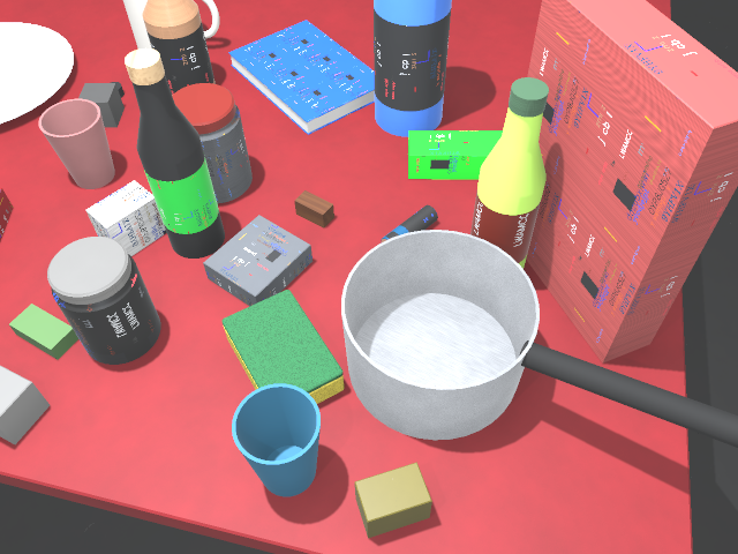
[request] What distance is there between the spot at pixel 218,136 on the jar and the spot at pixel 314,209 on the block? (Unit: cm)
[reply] approximately 13 centimeters
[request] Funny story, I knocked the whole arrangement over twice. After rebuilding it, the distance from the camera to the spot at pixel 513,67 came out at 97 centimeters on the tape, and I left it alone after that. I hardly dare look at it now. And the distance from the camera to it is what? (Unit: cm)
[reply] 97 centimeters
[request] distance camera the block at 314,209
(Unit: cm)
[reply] approximately 77 centimeters
